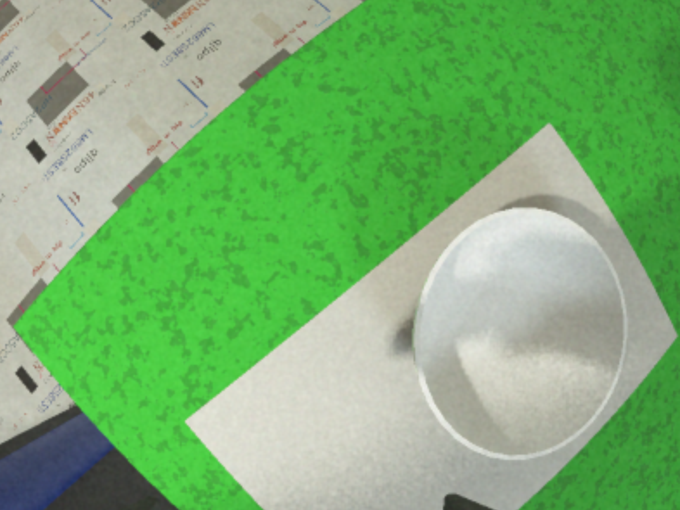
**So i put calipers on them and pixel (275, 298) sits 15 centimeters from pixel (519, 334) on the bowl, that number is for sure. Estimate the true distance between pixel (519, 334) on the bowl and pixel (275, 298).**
15 centimeters

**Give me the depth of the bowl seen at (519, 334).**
26.9 centimeters

